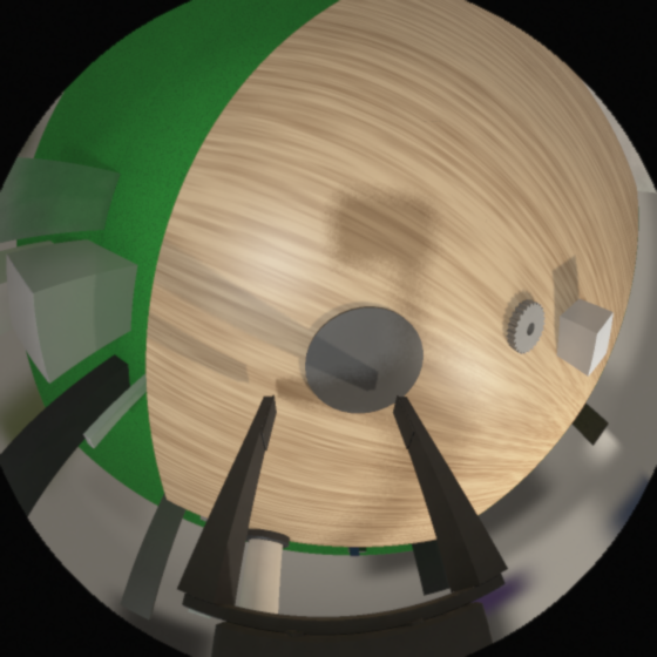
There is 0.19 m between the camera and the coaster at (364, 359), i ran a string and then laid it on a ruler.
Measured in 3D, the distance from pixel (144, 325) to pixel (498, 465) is 2.111 m.
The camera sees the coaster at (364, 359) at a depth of 0.19 m.
